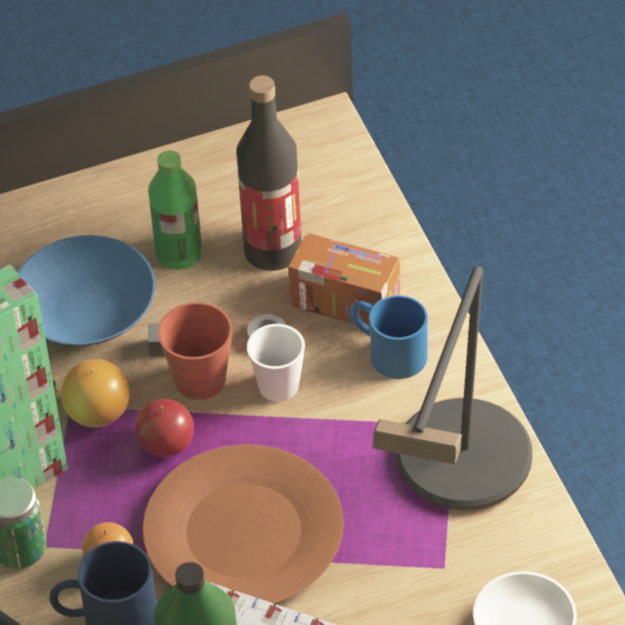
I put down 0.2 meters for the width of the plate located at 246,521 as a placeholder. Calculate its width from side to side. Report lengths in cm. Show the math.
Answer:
Depth ~ 319.3 cm
Opposite edges: (148, 503), (341, 537)
Size in the image = sqrt((341 - 148)**2 + (537 - 503)**2) = 196 px
Focal length ~ 2680 px
Real size = depth * size in the image / focal length = 319.3 * 196 / 2680 = 23.4 cm
